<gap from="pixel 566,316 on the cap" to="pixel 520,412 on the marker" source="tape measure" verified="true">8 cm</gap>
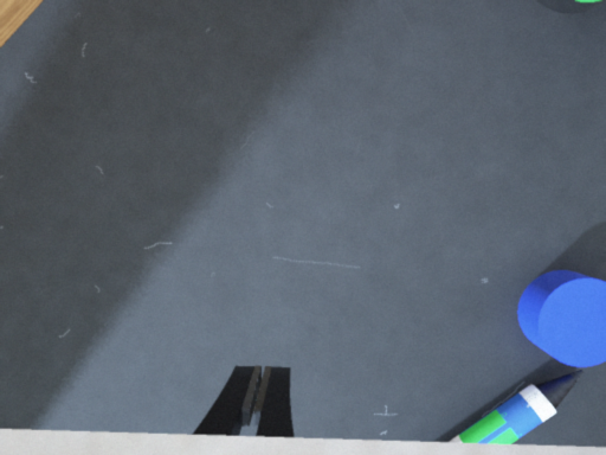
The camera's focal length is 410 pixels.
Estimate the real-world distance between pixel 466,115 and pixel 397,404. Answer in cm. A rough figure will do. 23 cm.
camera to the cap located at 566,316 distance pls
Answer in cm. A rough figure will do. 29 cm.
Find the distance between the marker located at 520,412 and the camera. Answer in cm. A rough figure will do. 31 cm.
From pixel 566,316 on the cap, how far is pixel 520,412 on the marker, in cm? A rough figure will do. 8 cm.
